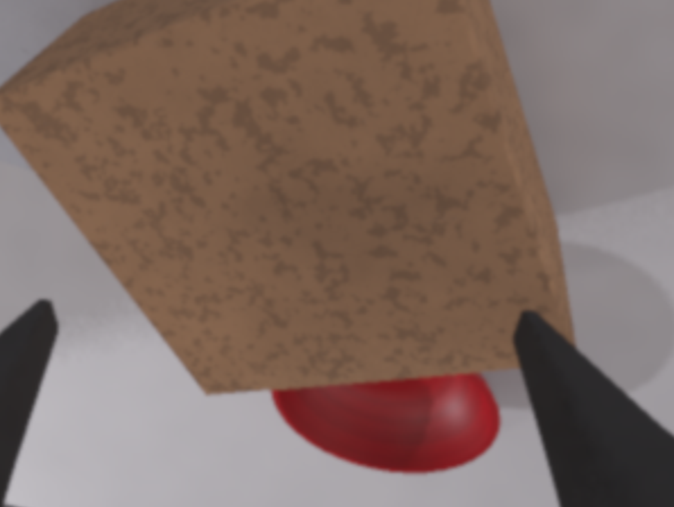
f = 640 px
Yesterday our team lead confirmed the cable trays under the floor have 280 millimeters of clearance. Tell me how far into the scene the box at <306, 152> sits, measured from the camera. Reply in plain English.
Measured from the camera, the box at <306, 152> is 140 millimeters away.
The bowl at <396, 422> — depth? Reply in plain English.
Relative to the camera, the bowl at <396, 422> sits at a depth of 286 millimeters.
